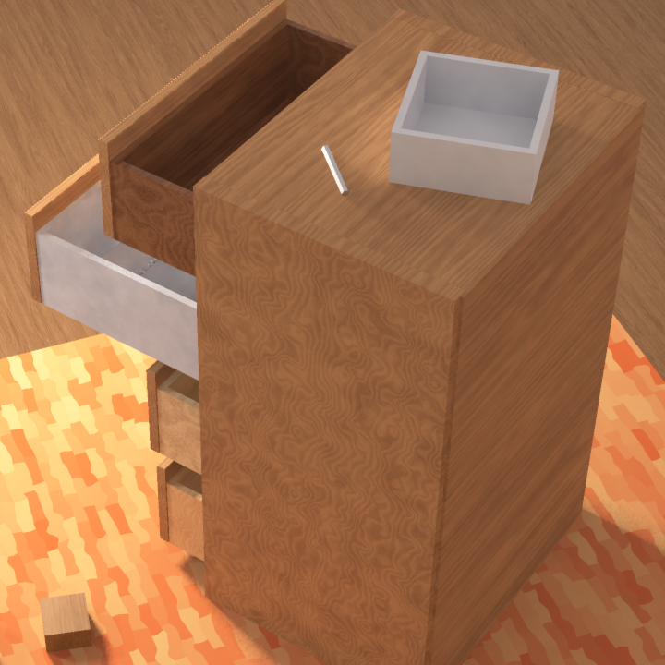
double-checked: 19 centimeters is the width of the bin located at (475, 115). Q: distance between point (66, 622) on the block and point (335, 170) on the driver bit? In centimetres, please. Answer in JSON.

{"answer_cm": 87}

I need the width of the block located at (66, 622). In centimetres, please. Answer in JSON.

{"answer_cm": 7}

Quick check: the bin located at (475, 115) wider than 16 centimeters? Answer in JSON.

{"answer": true}

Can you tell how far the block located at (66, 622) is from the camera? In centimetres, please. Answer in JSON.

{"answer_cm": 302}

